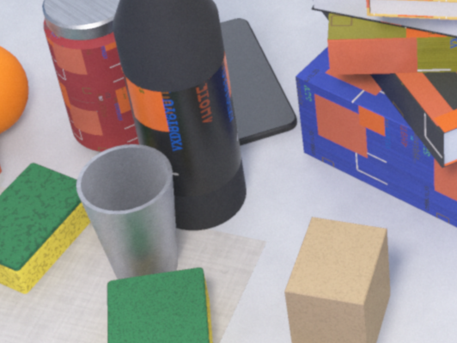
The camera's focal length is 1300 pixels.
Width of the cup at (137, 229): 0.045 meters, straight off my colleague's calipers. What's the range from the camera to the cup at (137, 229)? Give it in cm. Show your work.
Real size ~ 4.5 cm (as stated)
Endpoints: (88, 217), (173, 204)
Size in the image = sqrt((173 - 88)**2 + (217 - 204)**2) = 86 px
Distance = focal length * real size / size in the image = 1300 * 4.5 / 86 = 68.0 cm
